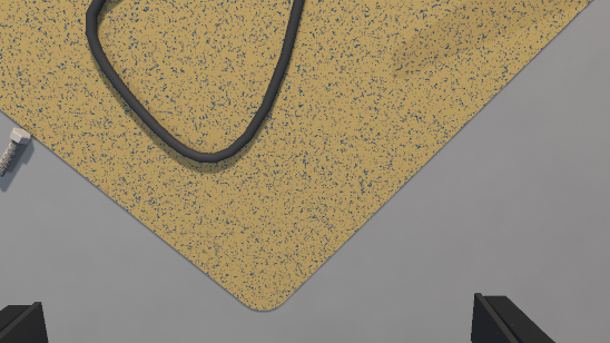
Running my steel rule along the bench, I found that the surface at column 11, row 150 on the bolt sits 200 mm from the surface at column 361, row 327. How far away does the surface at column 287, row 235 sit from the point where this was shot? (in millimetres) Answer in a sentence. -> The depth of the surface at column 287, row 235 is 238 mm.
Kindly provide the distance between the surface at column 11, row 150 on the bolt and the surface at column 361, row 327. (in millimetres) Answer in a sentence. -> The straight-line distance between the surface at column 11, row 150 on the bolt and the surface at column 361, row 327 is 200 mm.
